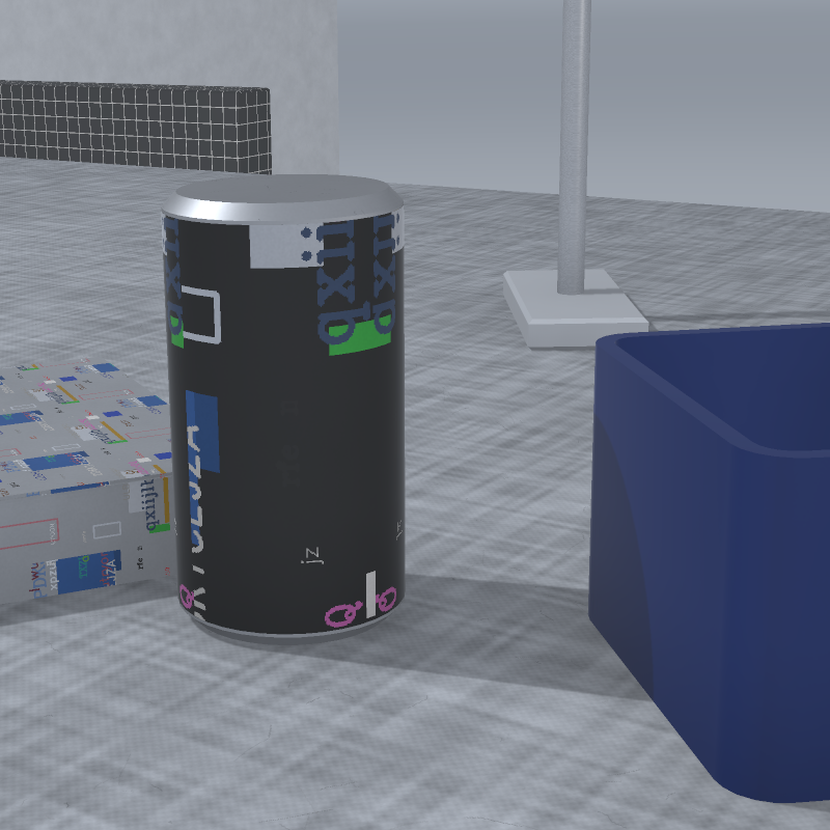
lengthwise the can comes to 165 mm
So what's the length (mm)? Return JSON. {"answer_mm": 165}
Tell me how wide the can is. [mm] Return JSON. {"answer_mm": 81}
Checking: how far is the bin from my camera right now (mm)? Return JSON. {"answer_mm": 446}
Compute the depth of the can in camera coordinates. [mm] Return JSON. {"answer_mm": 550}
